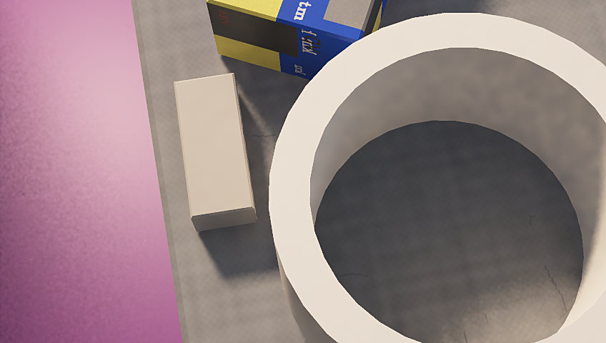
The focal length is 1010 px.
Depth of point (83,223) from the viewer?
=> approx. 1185 mm
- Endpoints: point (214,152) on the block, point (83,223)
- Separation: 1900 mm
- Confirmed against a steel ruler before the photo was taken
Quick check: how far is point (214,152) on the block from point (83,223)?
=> 1900 mm
